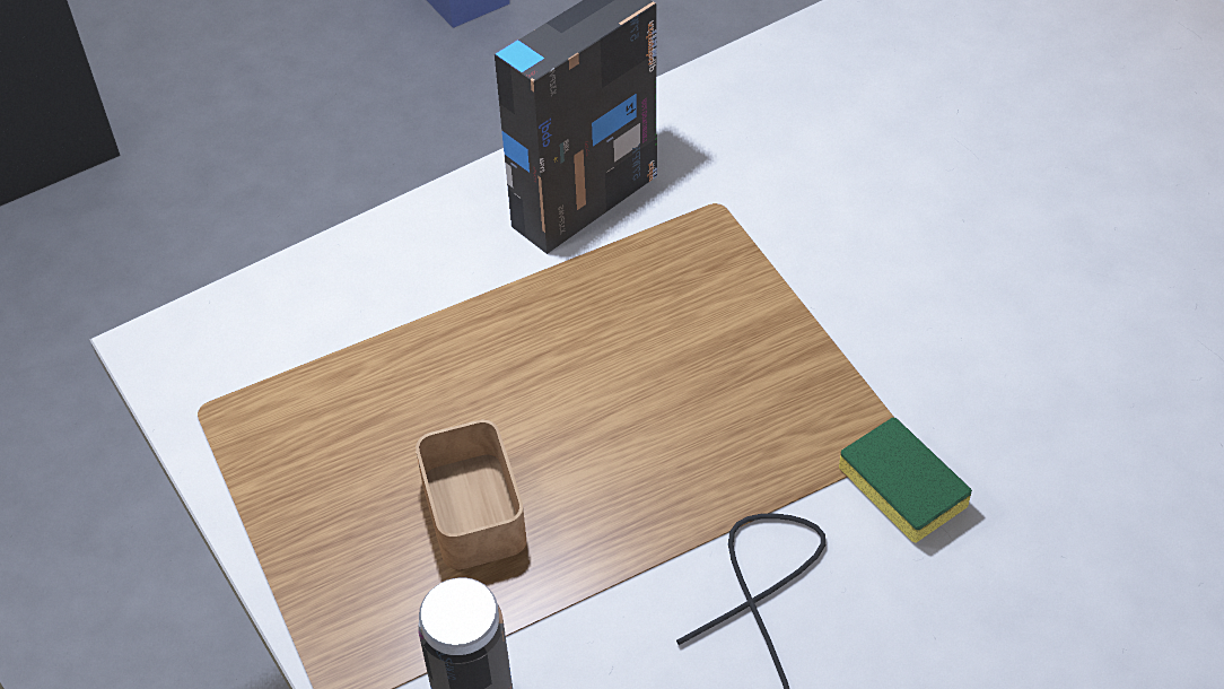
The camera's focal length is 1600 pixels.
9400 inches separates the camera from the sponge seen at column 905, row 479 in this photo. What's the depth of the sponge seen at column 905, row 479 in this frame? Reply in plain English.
It looks closer to 55.7 inches, so I'd double-check that 9400 inches.
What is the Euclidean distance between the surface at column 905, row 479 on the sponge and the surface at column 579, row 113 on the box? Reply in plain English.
Straight line: 18.3 inches.
